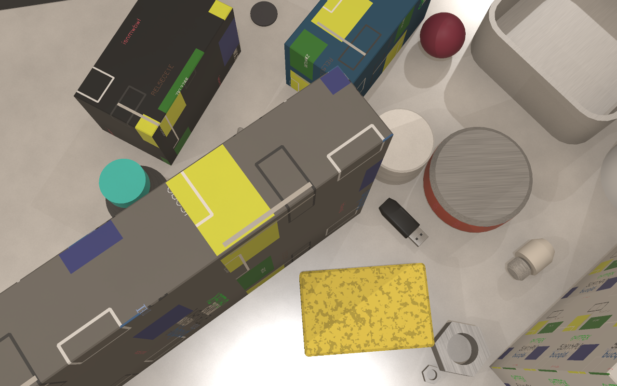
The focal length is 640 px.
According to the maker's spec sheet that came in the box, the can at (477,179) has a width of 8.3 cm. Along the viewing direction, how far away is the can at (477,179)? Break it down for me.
True span ≈ 8.3 cm (your figure)
Edges: (437, 146), (517, 213)
Span in the image = sqrt((517 - 437)^2 + (213 - 146)^2) = 104 px
Depth = focal length * true span / span in the image = 640 * 8.3 / 104 = 51.1 cm
